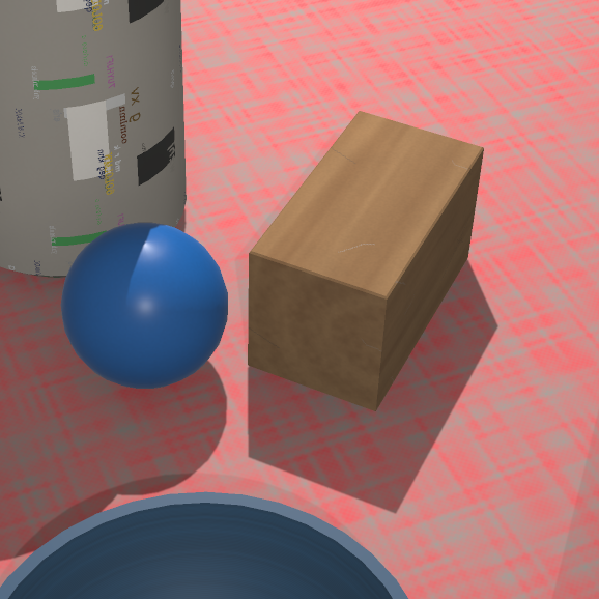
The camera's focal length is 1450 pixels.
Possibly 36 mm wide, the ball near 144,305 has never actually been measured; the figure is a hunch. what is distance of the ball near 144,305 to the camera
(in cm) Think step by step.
Physical size ≈ 4.1 cm
Endpoints: (61, 305), (227, 305)
Size in the image = 227 − 61 = 166 px
Distance = focal length × physical size ÷ size in the image = 1450 × 4.1 ÷ 166 = 35.8 cm
